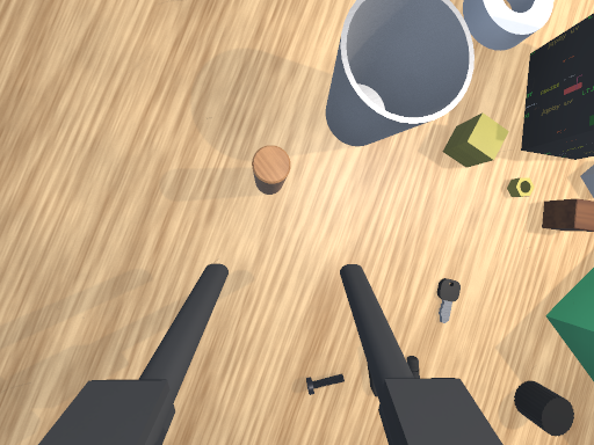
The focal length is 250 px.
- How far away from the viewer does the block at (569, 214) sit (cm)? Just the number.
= 20.8
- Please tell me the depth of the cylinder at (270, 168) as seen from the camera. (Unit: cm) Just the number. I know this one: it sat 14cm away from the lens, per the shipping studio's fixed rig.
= 14
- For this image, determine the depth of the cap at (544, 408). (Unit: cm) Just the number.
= 20.2
